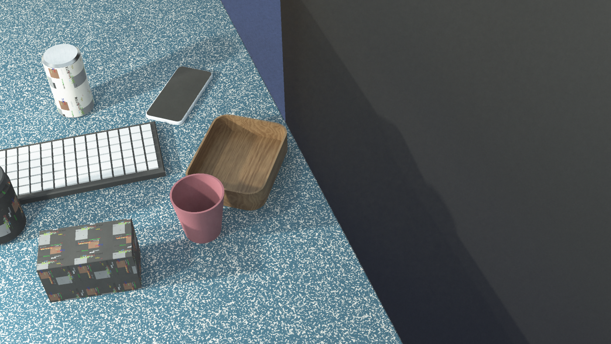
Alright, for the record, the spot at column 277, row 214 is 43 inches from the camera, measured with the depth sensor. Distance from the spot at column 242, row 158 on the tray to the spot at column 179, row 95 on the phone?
7.2 inches

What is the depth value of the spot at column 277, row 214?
43 inches

